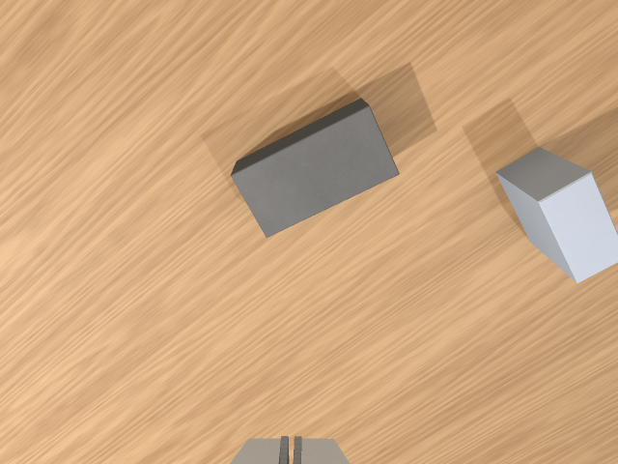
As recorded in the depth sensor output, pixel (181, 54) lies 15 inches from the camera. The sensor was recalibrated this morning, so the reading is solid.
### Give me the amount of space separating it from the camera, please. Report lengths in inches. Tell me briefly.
15 inches, going by the figure you gave.

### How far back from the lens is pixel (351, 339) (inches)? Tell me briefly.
19 inches.

